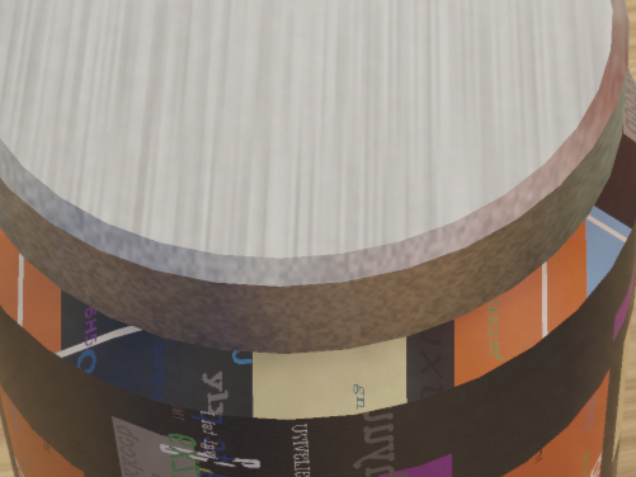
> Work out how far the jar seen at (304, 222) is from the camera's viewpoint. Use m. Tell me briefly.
Around 0.237 m.
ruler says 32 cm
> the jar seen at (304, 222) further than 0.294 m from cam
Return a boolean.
true
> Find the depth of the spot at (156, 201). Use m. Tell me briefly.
That's 0.324 m.
